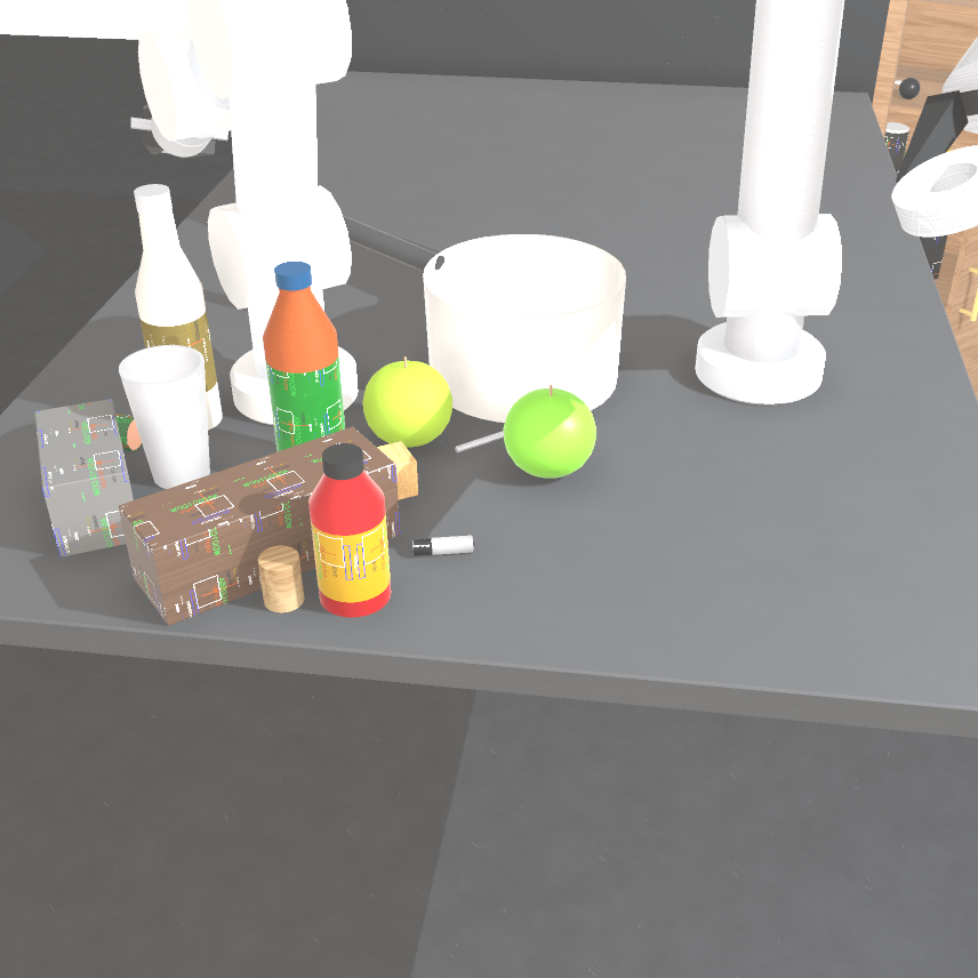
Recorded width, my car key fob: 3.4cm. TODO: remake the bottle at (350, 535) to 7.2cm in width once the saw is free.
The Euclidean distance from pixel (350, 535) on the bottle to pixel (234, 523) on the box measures 9.5cm.
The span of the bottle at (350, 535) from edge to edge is 5.4cm.
